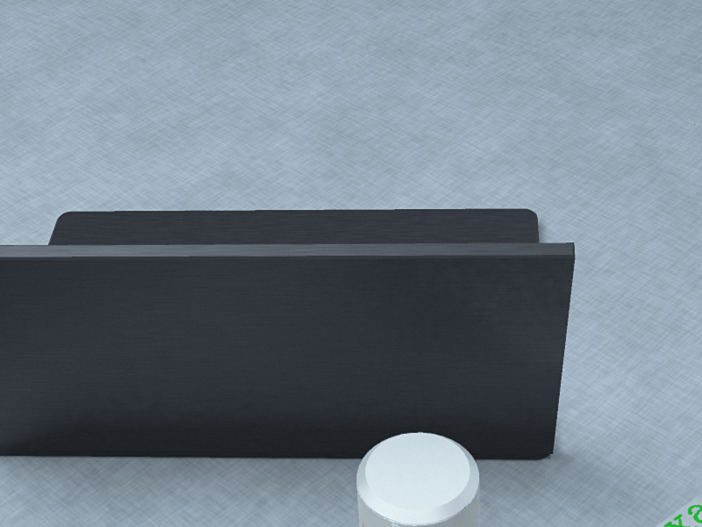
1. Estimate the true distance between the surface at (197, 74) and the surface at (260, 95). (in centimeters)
6.2
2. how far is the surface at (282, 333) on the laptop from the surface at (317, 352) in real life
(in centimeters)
2.4
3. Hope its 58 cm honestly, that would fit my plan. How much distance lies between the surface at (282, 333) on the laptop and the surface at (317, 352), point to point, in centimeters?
2.4
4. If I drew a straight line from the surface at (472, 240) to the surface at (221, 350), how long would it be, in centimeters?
27.7
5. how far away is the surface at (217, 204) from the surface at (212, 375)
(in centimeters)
29.1
